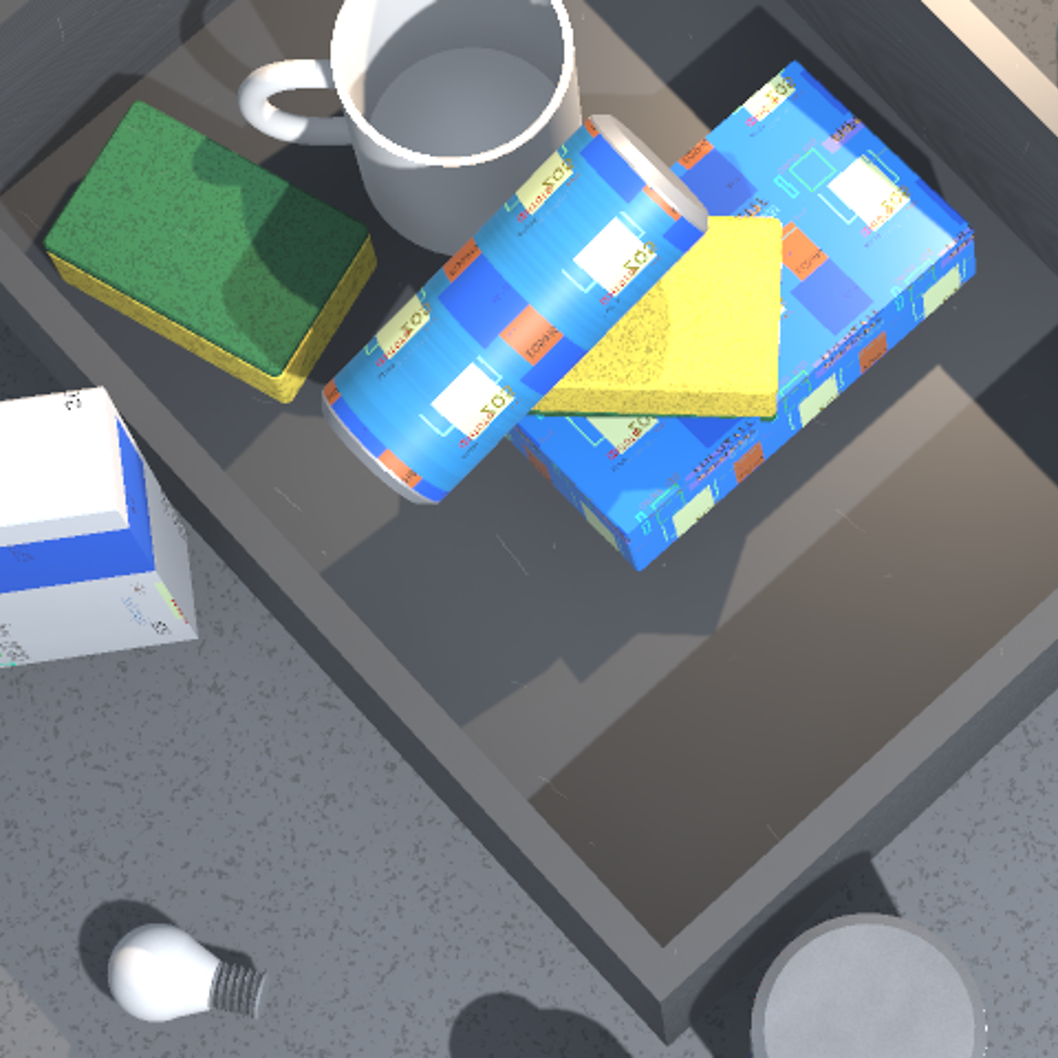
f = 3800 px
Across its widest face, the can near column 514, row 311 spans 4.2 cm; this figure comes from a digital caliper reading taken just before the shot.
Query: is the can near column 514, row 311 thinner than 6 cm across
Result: Yes.
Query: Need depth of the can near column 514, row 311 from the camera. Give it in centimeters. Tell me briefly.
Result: Depth: 97.2 cm.
